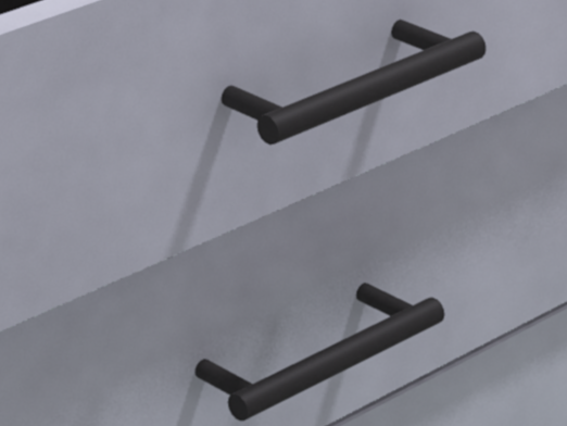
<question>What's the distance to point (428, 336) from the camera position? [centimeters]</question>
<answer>109.5</answer>
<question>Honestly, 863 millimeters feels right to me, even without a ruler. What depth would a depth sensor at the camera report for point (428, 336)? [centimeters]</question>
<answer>109.5</answer>
